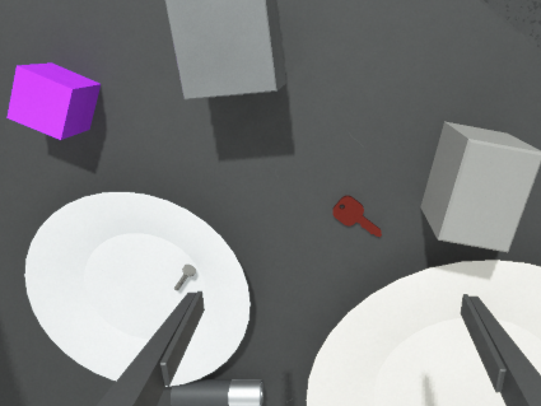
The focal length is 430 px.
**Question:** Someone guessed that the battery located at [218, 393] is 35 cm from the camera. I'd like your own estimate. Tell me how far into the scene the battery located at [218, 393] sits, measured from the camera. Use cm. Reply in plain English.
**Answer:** Depth: 34.4 centimetres.

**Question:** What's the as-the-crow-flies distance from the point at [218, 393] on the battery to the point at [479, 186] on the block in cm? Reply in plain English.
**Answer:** That's roughly 25 centimetres.

